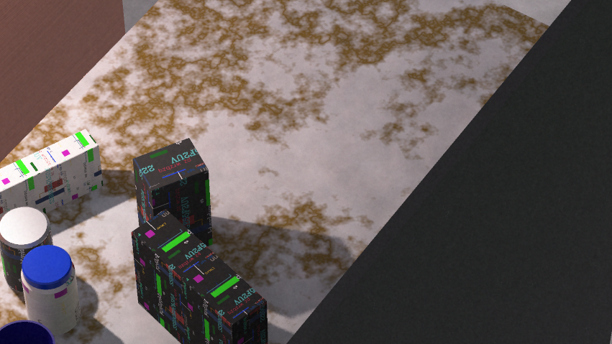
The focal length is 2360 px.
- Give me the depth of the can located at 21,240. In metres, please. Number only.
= 3.23
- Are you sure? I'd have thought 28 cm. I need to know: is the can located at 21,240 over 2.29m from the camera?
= yes
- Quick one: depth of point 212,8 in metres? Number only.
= 3.66
